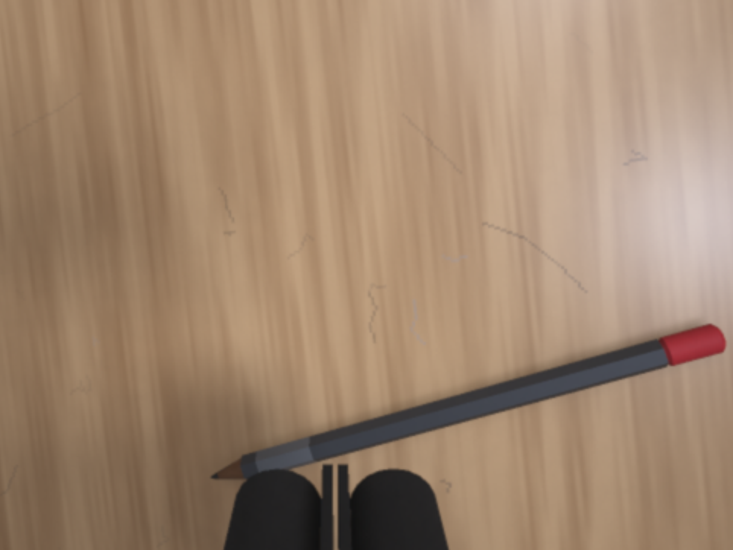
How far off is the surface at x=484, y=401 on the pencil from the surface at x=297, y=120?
~8.6 cm
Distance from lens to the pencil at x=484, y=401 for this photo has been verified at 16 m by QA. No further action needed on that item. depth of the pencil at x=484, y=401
16 m can't be right. It looks like about 16 cm.
